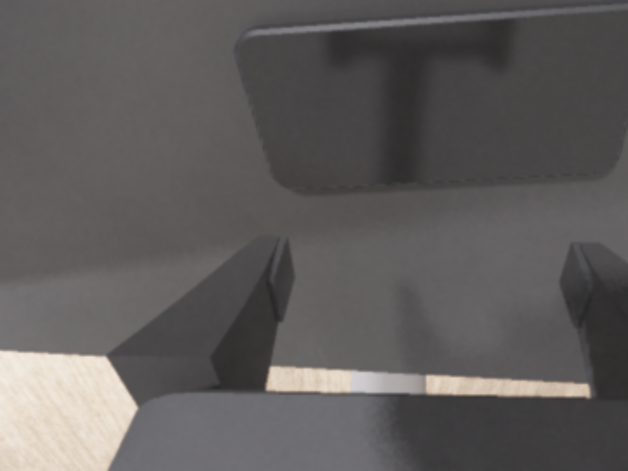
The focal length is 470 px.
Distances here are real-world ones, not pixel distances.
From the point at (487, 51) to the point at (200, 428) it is 6 in.
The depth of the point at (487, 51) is 6.4 in.
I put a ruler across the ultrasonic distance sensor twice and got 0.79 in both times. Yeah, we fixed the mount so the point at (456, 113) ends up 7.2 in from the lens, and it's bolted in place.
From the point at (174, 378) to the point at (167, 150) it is 6 in.
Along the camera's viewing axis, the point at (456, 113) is 7.2 in out.
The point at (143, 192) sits 10 in from the camera.
